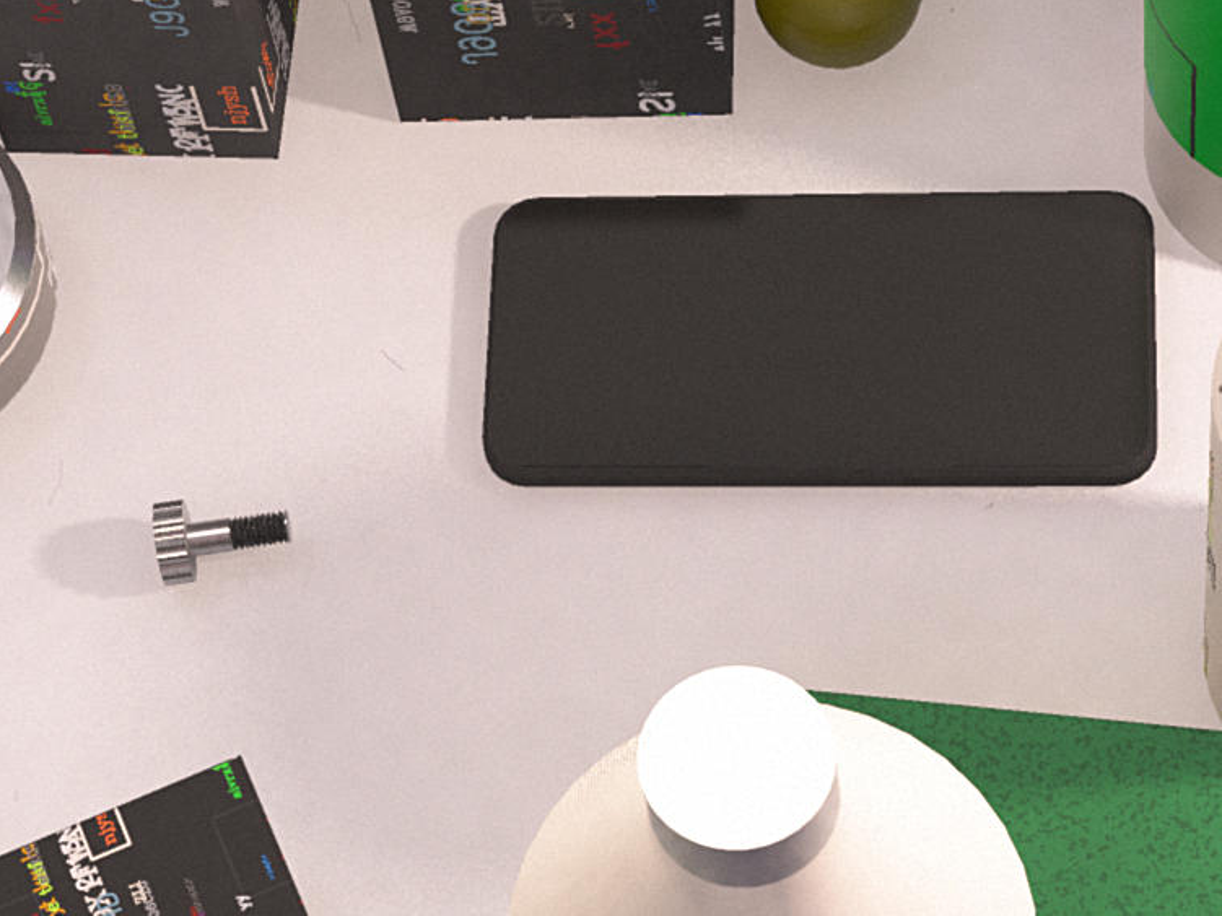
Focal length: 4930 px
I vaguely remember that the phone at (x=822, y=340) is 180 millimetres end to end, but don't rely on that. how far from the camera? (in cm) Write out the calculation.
Actual size ≈ 15.1 cm
Edge pixels: (488, 340), (1155, 338)
Size in the image = √((1155 - 488)² + (340 - 338)²) = 667 px
Distance from the camera = focal length · actual size / size in the image = 4930 · 15.1 / 667 = 111.6 cm
